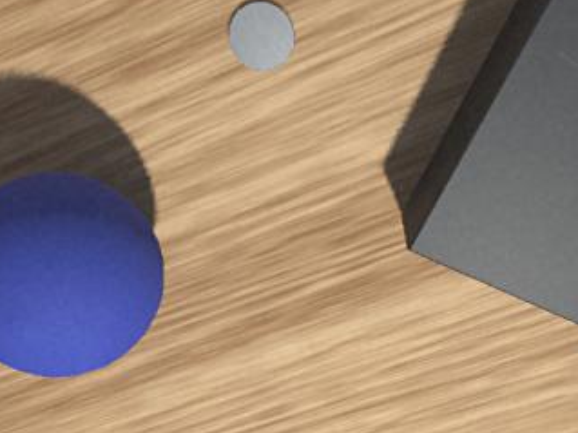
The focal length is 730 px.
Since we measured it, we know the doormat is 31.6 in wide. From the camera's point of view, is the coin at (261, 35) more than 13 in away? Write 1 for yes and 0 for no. 0
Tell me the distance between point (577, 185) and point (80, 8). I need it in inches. 6.5
